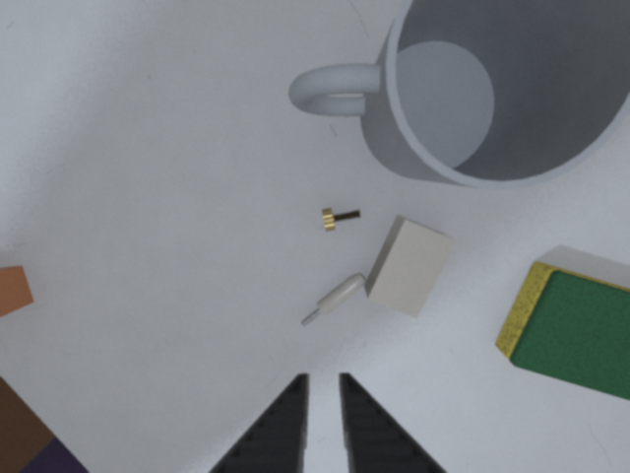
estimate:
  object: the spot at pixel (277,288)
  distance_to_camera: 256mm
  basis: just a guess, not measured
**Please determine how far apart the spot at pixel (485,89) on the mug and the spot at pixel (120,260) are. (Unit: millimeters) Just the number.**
260

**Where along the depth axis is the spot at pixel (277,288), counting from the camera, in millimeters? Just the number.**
219

